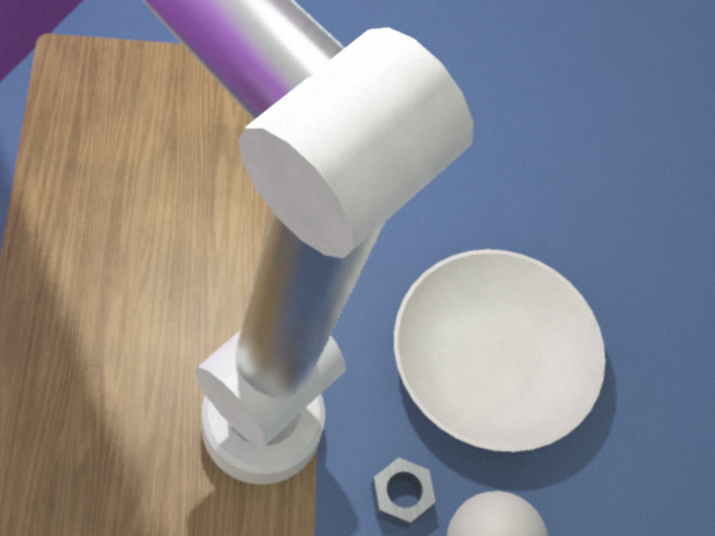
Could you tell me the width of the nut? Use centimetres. 4.3
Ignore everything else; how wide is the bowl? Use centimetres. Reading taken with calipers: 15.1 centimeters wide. 15.1
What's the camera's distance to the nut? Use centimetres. 87
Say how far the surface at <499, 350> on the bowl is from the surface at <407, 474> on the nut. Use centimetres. 12.1
